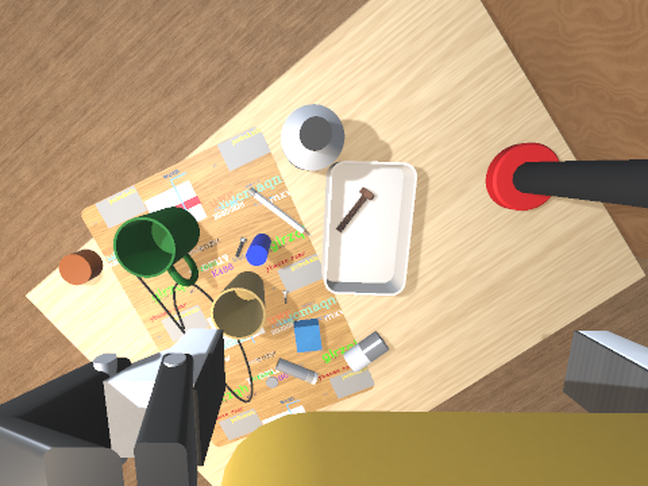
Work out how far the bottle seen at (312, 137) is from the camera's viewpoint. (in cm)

31.5 cm

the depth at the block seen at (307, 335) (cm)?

50.5 cm

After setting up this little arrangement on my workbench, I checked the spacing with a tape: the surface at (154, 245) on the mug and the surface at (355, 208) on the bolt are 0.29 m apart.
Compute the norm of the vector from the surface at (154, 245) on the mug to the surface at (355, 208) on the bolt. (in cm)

29 cm

